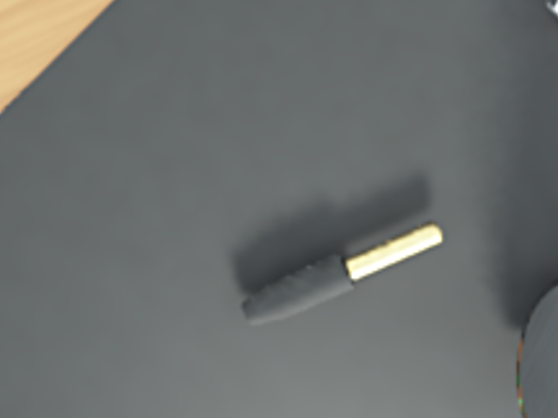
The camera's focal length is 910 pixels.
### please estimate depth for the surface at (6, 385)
Along the camera's viewing axis, the surface at (6, 385) is 17.9 centimeters out.

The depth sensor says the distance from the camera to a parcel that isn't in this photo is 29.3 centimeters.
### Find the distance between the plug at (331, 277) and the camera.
The plug at (331, 277) is at a depth of 16.9 centimeters.

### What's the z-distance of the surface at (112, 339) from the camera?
The surface at (112, 339) has a depth from the camera of 17.7 centimeters.

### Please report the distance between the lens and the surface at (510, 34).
The camera is separated from the surface at (510, 34) by 15.8 centimeters.

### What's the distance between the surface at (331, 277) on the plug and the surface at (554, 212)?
The Euclidean distance from the surface at (331, 277) on the plug to the surface at (554, 212) measures 4.3 centimeters.

